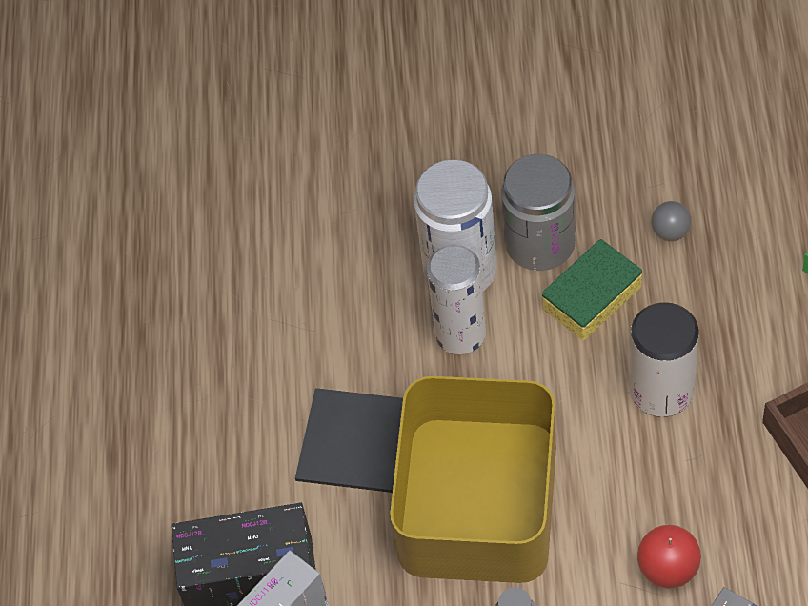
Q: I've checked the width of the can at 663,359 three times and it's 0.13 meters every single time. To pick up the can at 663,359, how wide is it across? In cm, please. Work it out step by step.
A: Physical span ~ 13.0 cm (as stated)
Answer: 13.0 cm
